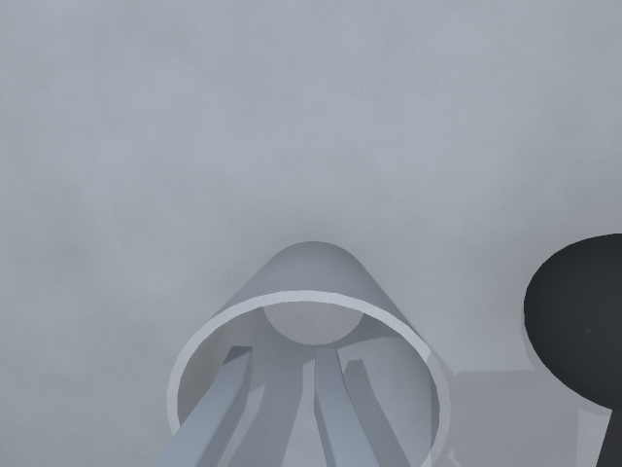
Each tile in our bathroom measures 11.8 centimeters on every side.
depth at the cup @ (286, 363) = 16.4 centimeters
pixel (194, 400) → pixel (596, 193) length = 18.1 centimeters
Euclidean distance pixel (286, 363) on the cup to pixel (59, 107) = 15 centimeters
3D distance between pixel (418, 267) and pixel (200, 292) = 10.7 centimeters
